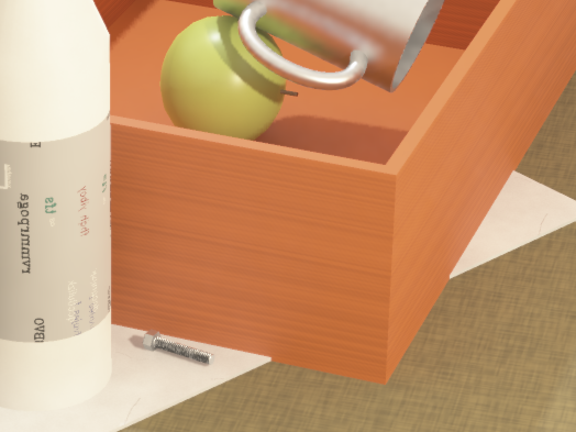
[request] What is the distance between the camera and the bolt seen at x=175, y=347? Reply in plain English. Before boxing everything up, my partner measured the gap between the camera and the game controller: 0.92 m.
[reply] 1.38 m, roughly.
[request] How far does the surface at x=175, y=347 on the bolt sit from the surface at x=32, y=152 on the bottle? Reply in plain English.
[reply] Estimated: 0.16 m.
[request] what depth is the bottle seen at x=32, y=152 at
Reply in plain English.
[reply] Its depth is about 1.27 m.
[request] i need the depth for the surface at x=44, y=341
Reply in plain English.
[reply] It's roughly 1.32 m from the lens.
